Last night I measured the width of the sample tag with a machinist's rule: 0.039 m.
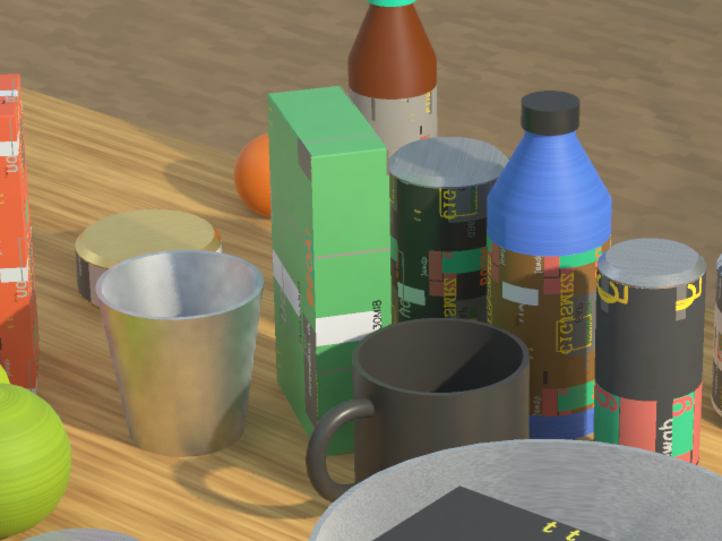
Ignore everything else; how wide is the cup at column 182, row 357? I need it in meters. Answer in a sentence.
That'd be about 0.07 m.
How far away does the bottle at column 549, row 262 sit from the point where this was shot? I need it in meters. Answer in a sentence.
It's about 1.46 m away.
